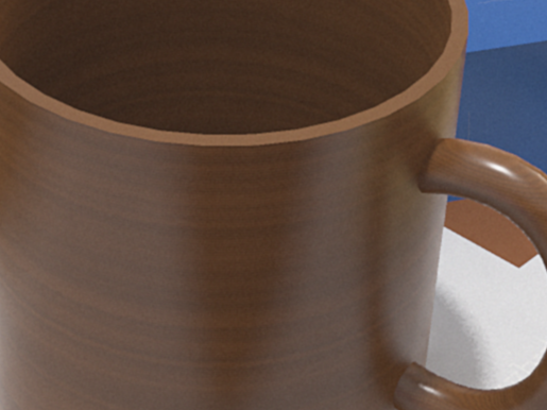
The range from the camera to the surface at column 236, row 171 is 0.269 meters.
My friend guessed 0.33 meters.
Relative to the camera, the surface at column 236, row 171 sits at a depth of 0.269 meters.
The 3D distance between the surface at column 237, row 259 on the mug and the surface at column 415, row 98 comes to 0.04 meters.
